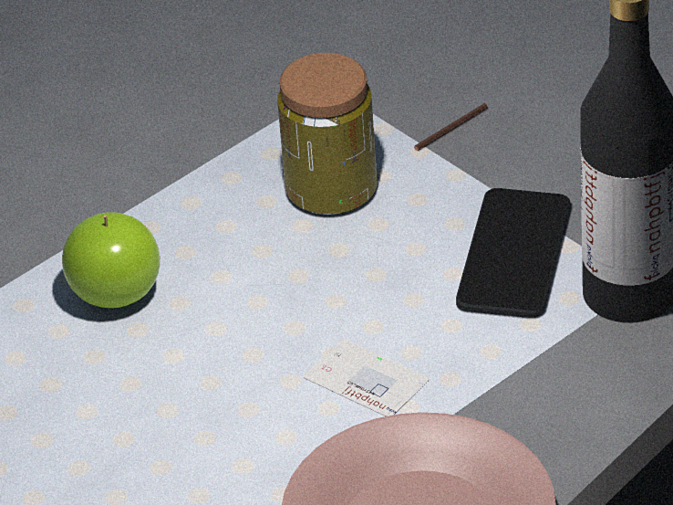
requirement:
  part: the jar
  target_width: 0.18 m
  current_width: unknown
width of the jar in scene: 0.08 m.
